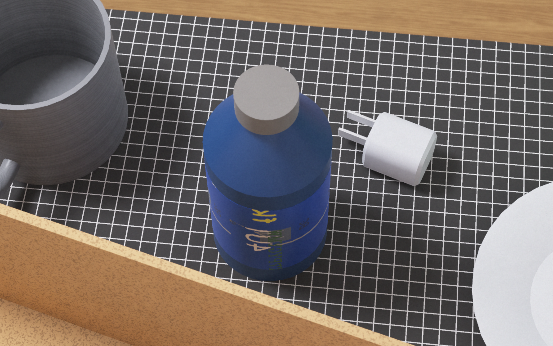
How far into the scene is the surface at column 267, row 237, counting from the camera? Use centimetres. 61 cm
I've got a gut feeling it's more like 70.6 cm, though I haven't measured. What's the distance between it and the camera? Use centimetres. 61 cm
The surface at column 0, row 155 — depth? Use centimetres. 66.7 cm
